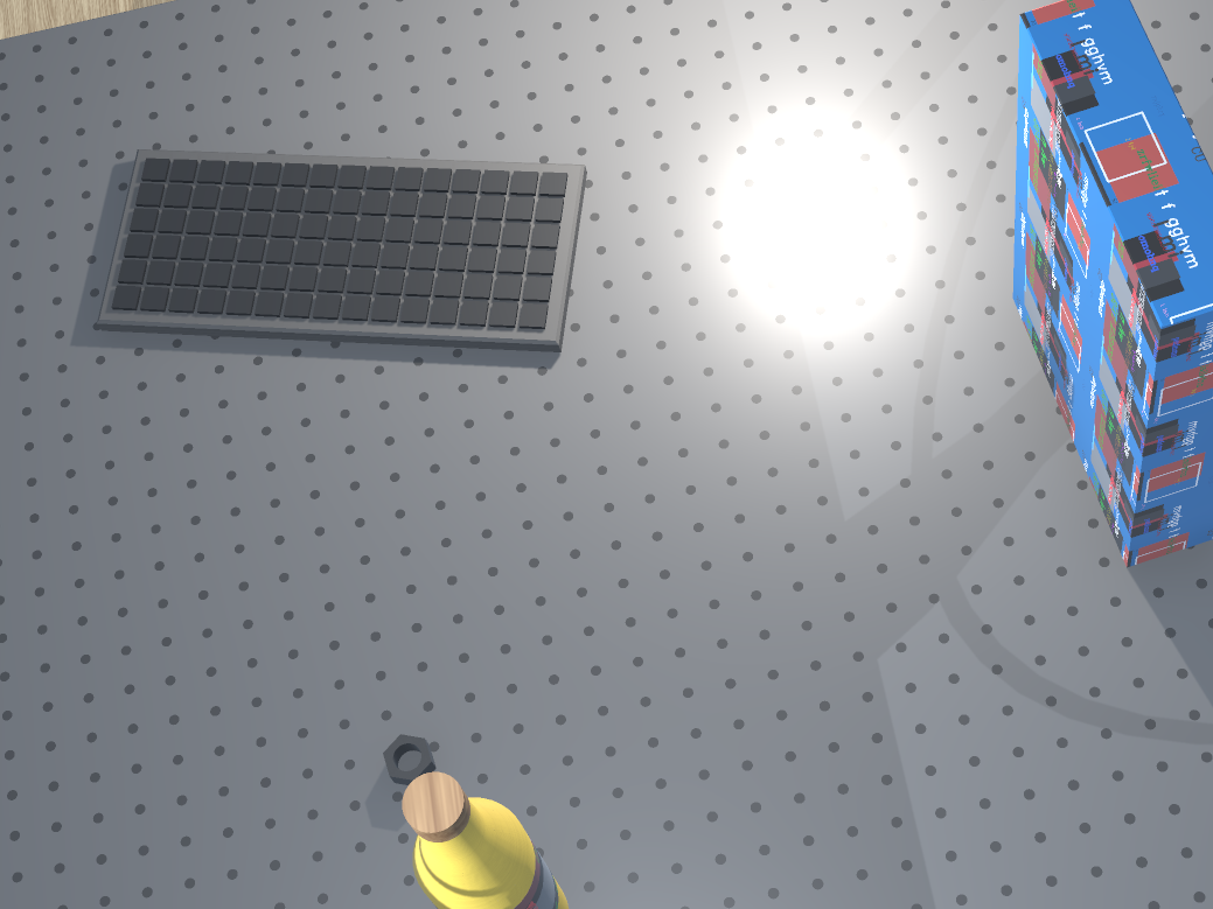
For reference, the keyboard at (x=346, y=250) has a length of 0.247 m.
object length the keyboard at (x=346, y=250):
0.247 m
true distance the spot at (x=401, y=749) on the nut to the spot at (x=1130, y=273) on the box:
0.424 m
